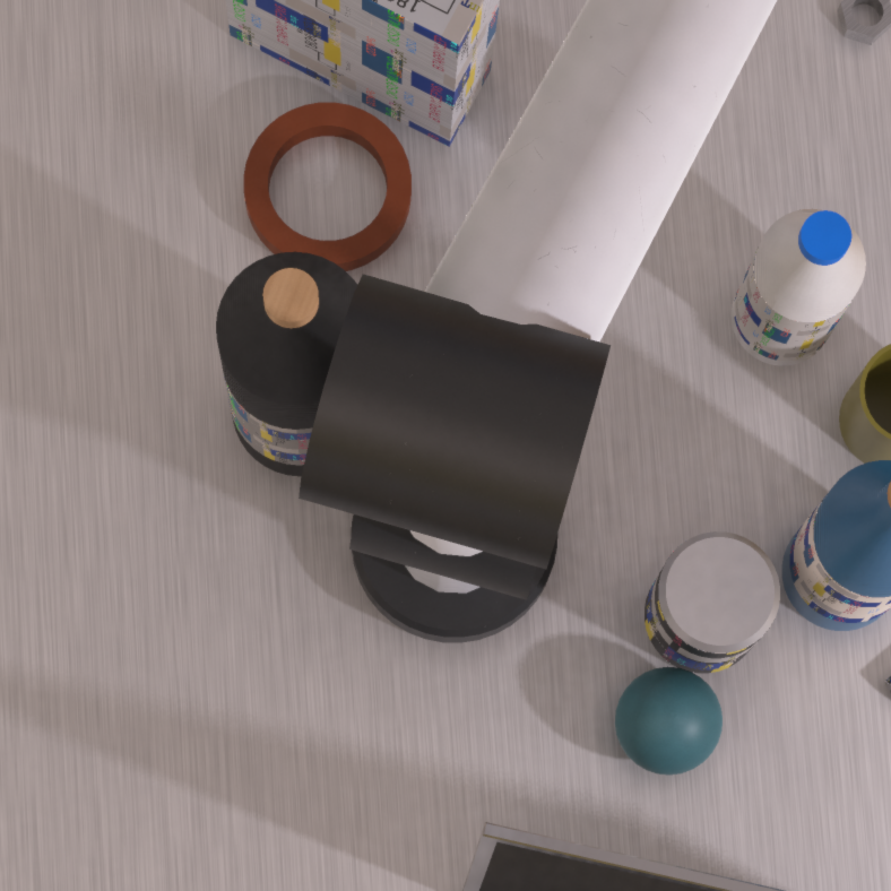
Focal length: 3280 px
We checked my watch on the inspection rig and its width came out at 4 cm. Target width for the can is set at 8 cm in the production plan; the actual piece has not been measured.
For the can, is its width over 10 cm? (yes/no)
No
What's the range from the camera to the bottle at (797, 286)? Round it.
195 cm
